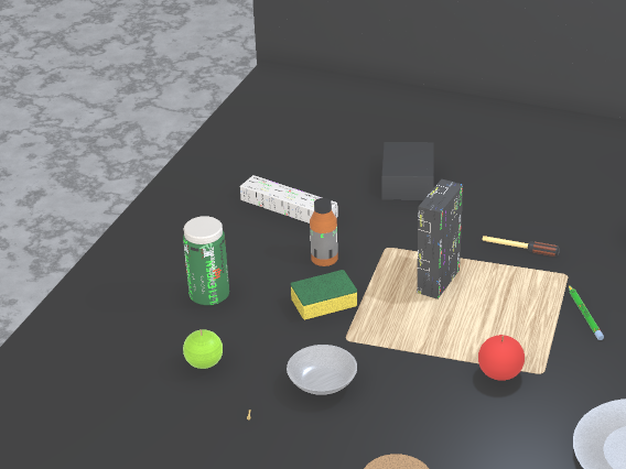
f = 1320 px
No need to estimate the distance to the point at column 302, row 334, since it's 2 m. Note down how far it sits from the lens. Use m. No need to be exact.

2 m

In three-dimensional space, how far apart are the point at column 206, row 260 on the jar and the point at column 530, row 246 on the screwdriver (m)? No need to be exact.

0.5 m

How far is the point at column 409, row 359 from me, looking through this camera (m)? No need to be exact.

1.9 m

